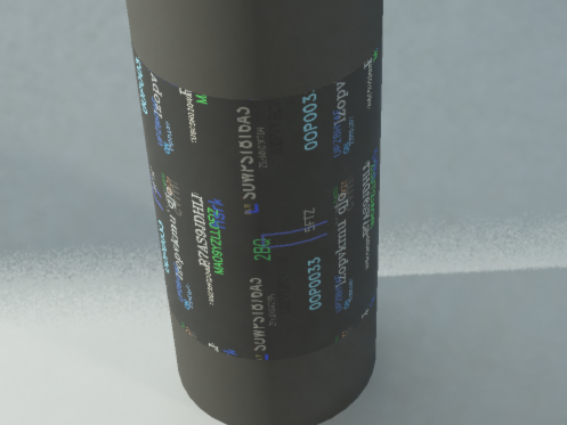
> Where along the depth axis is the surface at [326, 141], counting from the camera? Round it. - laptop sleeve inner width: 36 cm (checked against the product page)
35 cm.
